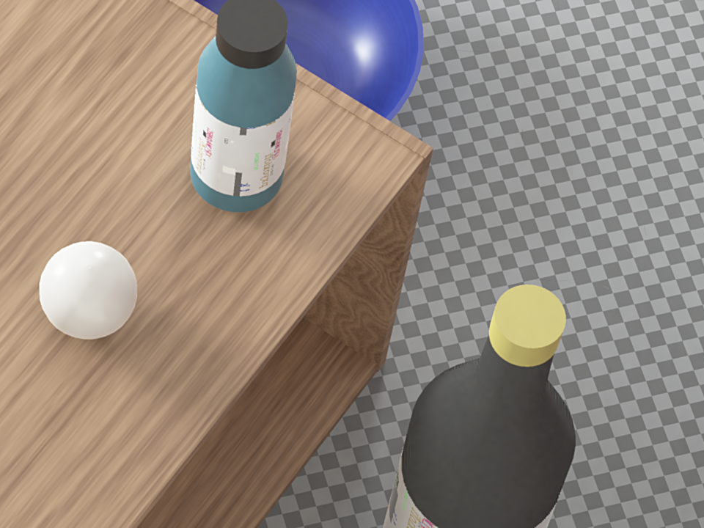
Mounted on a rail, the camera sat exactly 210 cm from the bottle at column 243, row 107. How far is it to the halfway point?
105 cm
